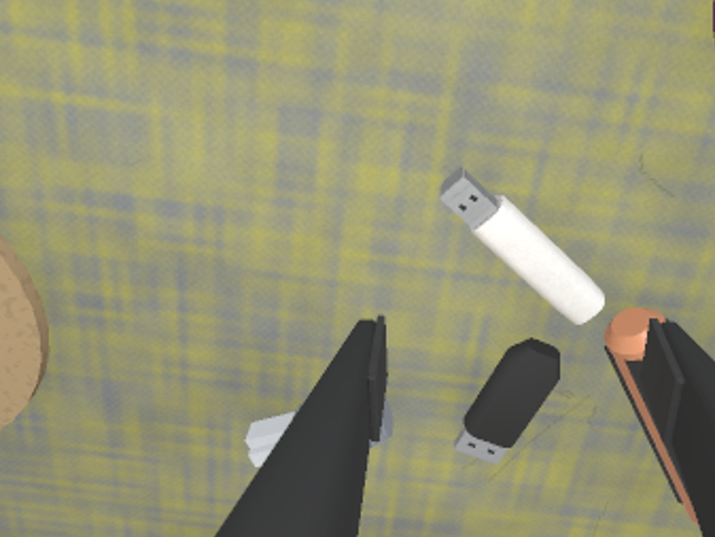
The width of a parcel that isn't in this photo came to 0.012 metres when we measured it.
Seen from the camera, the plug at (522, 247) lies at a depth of 0.154 metres.
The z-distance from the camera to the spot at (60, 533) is 0.252 metres.
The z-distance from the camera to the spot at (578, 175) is 0.151 metres.
